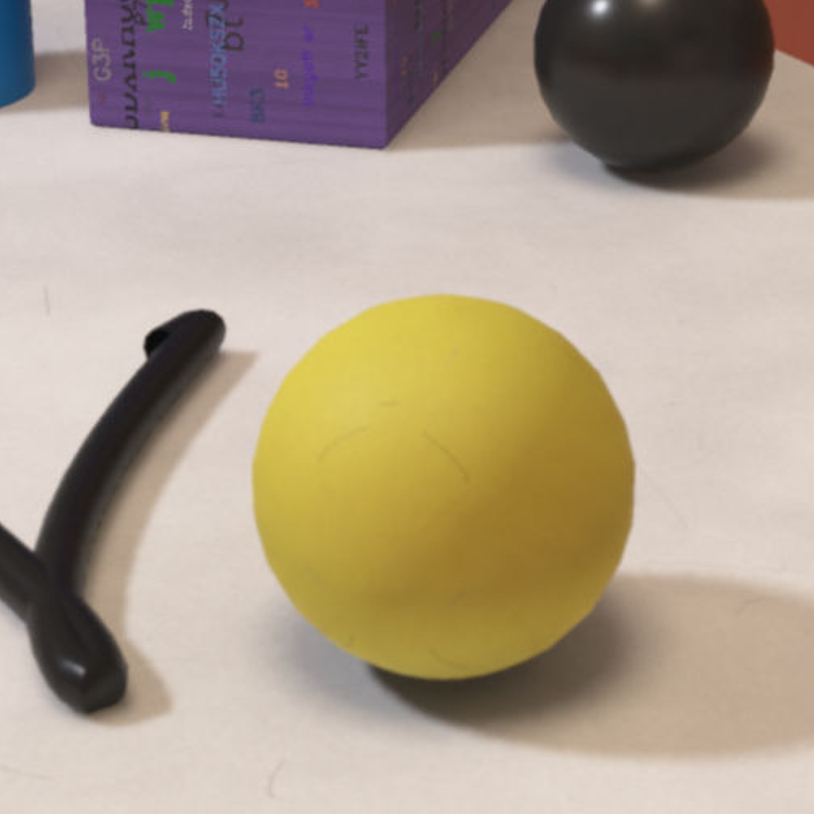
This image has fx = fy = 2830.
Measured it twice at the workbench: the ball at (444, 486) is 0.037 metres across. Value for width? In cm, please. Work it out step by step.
Real size = 3.7 cm (as stated)
No estimate is needed, so the answer is 3.7 cm.
